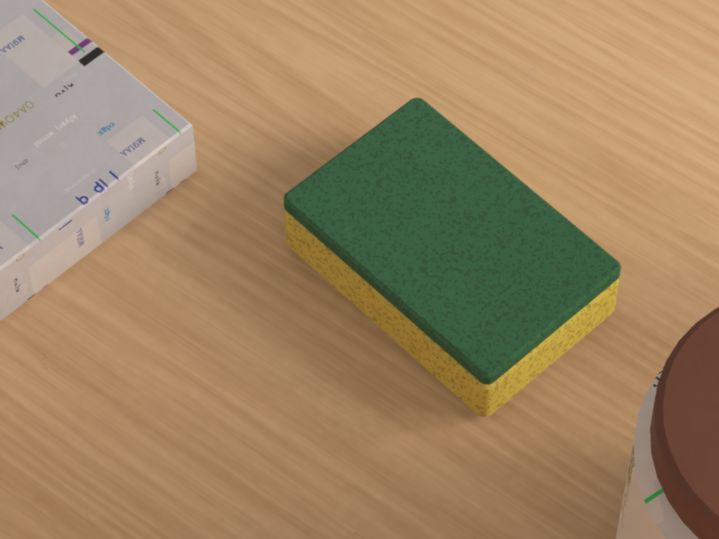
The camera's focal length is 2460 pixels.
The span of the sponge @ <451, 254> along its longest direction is 93 mm.
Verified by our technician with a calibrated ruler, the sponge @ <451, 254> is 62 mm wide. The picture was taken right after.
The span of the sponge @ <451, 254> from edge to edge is 62 mm.
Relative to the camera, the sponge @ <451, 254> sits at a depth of 734 mm.
